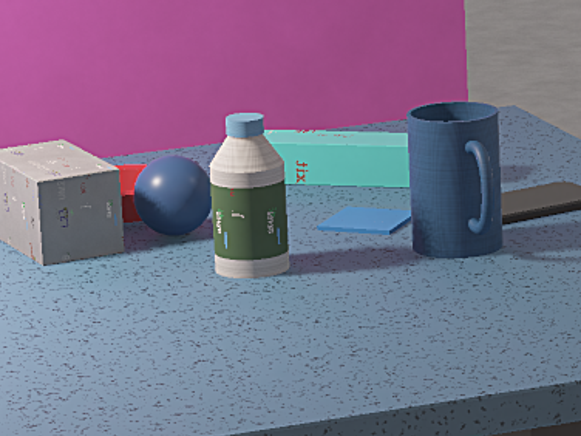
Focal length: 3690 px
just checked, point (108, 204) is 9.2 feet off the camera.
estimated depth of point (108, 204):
9.2 feet
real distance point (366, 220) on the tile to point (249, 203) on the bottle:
0.6 feet
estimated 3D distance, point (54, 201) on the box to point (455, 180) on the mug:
1 foot
